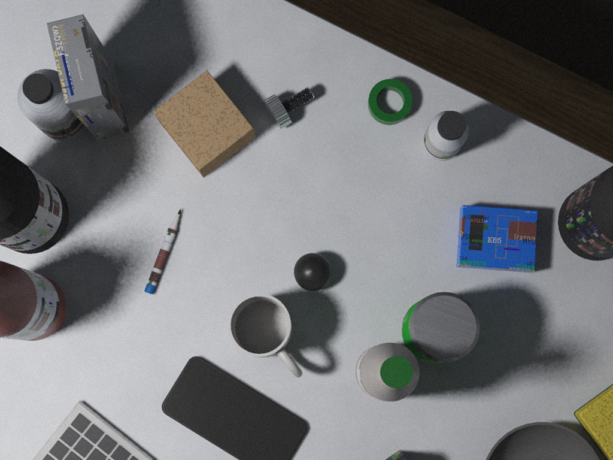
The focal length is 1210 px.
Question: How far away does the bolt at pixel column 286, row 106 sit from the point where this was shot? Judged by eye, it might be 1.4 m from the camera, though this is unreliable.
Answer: 1.37 m

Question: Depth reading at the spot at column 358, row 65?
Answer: 1.41 m

